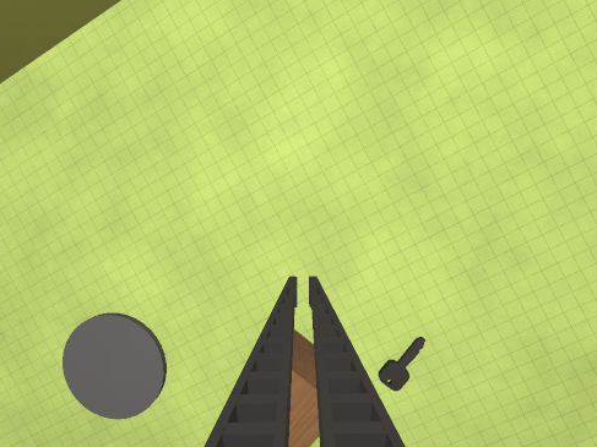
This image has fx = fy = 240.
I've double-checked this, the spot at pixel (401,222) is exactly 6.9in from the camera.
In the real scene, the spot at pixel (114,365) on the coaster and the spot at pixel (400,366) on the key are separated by 8.8in, point to point.
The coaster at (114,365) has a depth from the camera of 7.8in.
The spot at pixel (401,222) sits 6.9in from the camera.
